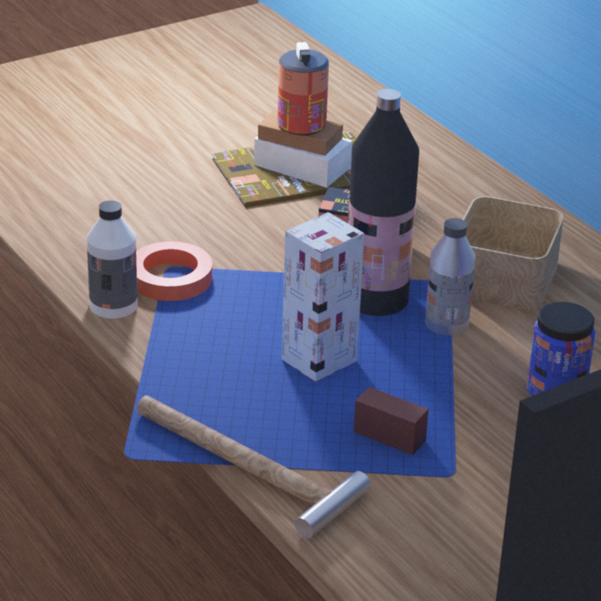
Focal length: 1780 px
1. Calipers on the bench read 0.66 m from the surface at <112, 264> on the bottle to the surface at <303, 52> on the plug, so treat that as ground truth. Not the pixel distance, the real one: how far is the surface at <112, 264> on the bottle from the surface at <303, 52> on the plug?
0.66 m
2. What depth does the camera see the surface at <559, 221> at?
3.39 m
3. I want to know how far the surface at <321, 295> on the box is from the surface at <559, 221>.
0.62 m
